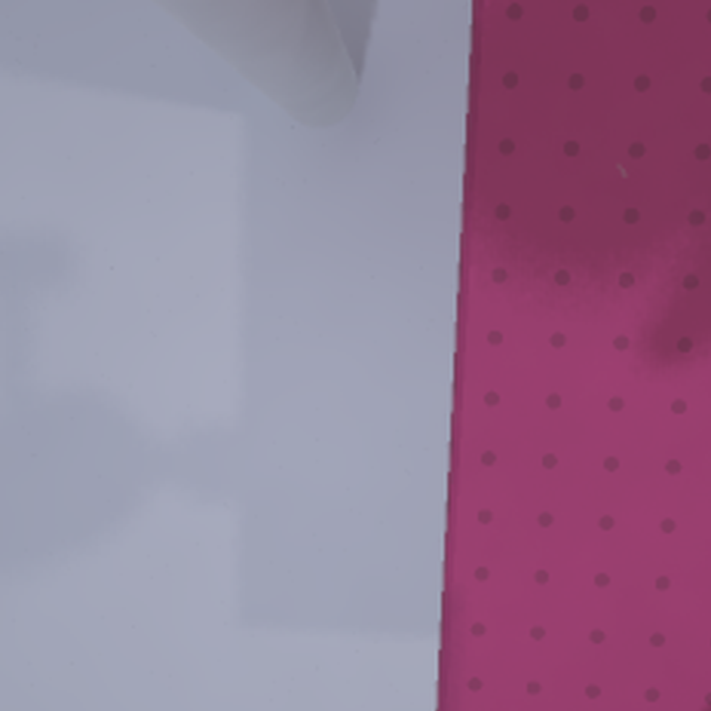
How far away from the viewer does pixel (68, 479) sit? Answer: It's roughly 1.242 m from the lens.
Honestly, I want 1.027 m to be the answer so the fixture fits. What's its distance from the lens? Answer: It's about 1.242 m away.
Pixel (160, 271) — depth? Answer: Pixel (160, 271) sits about 1.201 m away.
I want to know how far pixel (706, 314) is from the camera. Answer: Close to 0.301 m.
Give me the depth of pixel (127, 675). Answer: About 1.274 m from the camera.
